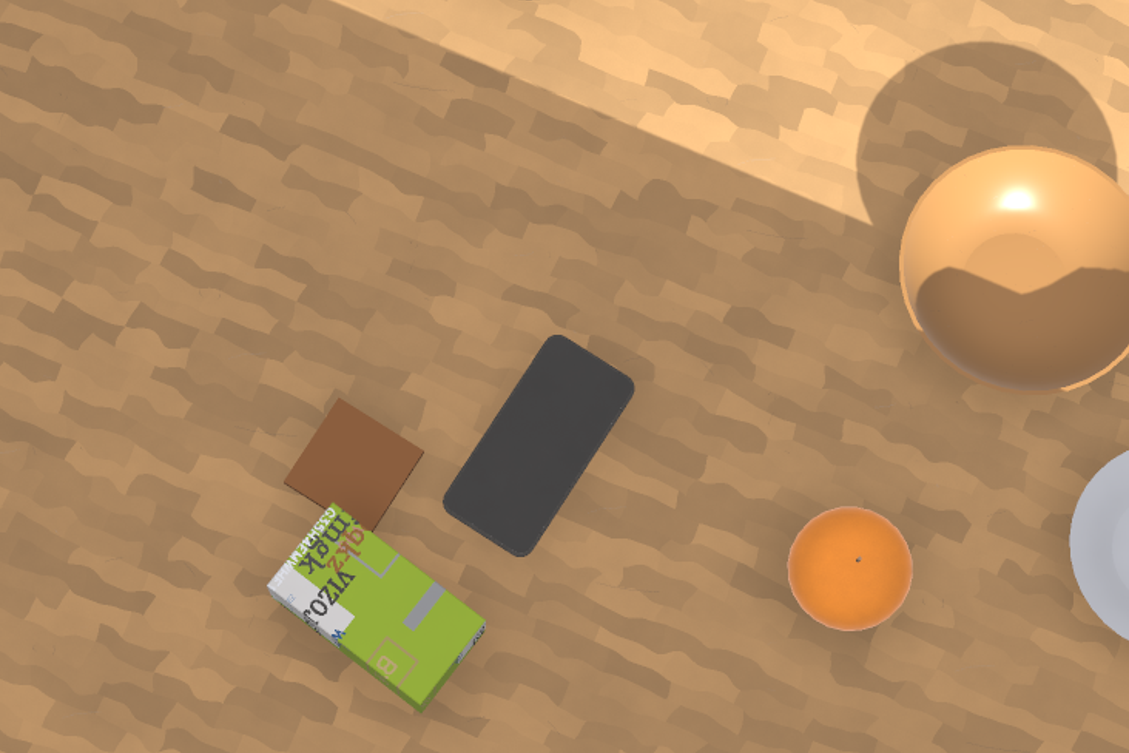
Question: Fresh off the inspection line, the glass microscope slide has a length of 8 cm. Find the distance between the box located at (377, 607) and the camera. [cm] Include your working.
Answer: True span ≈ 13.2 cm
Edges: (297, 545), (455, 668)
Span in the image = √((455 - 297)² + (668 - 545)²) = 200 px
Focal length ≈ 2890 px
Distance from the camera = focal length · true span / span in the image = 2890 · 13.2 / 200 = 190.7 cm
